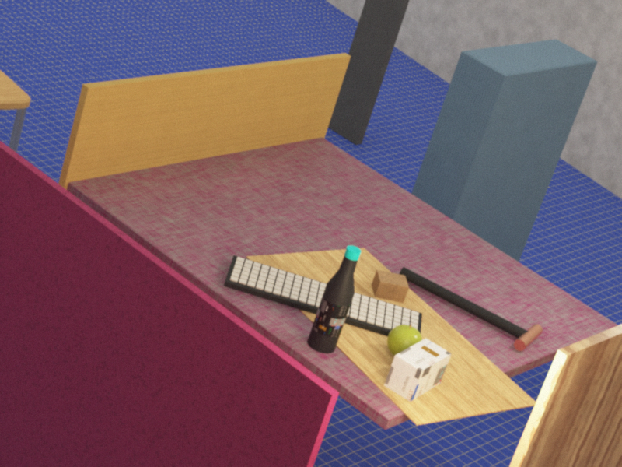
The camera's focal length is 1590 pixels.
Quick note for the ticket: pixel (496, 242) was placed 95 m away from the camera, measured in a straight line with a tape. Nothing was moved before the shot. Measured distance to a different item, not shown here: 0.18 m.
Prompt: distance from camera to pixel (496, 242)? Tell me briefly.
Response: About 5.07 m, going by the photo. Is 95 m a typo?

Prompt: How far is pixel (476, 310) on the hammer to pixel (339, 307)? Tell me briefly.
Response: Close to 0.49 m.

